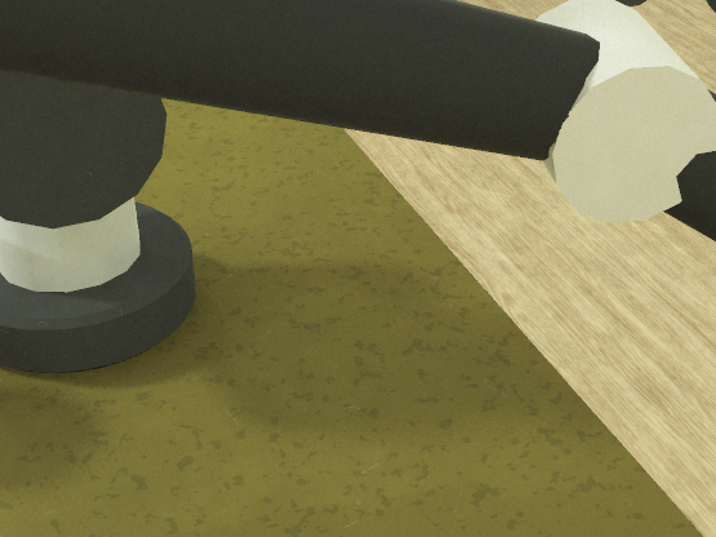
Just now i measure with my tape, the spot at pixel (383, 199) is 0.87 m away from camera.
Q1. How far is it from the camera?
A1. 0.87 m

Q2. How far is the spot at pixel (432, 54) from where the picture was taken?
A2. 0.425 m

